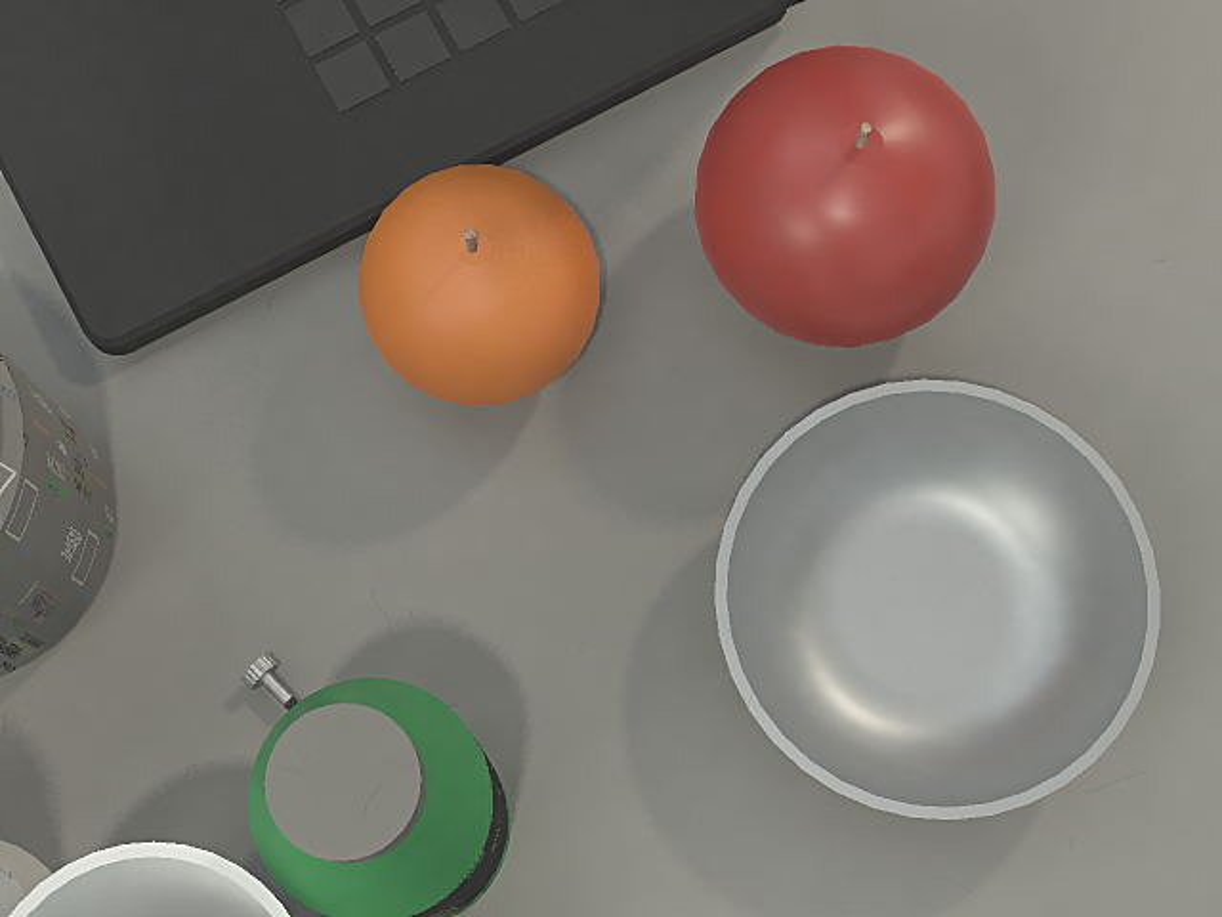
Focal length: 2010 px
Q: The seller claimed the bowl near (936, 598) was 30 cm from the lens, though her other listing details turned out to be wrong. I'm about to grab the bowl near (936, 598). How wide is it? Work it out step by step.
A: Depth ≈ 50.7 cm
Edge pixels: (715, 599), (1158, 599)
Size in pixels = 1158 - 715 = 443 px
Real size = depth × size in pixels / focal length = 50.7 × 443 / 2010 = 11.2 cm
